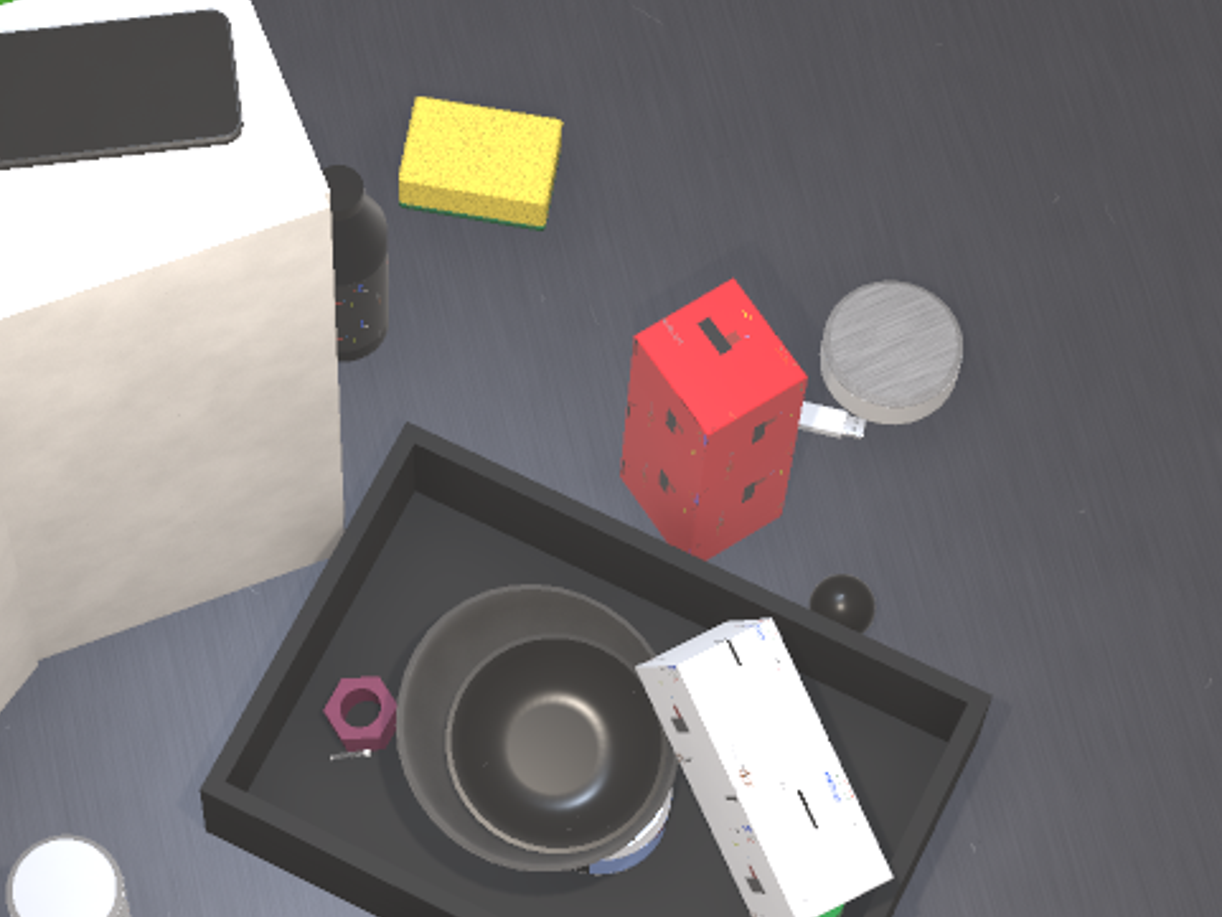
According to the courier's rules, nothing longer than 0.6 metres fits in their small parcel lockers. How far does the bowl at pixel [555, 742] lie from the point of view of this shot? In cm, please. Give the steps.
Real size ≈ 12.4 cm
Endpoints: (459, 792), (649, 696)
Size in the image = √((649 − 459)² + (792 − 696)²) = 213 px
Focal length ≈ 4340 px
Distance = focal length × real size / size in the image = 4340 × 12.4 / 213 = 252.7 cm
